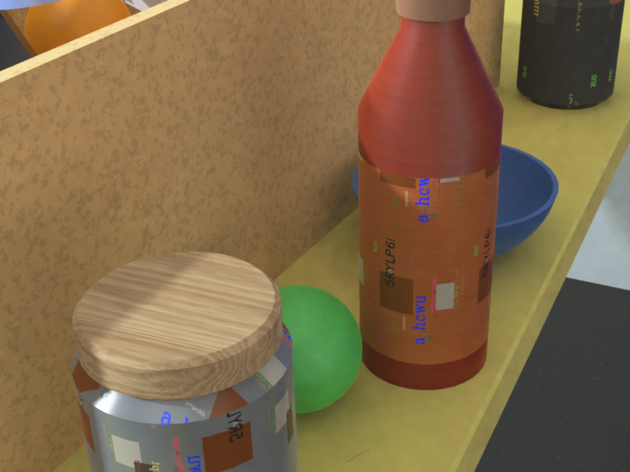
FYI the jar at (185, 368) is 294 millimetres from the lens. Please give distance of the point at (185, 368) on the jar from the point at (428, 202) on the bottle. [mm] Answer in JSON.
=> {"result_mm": 157}
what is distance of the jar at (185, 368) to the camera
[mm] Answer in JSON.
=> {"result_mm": 294}
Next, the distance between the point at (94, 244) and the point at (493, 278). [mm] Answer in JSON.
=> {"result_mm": 231}
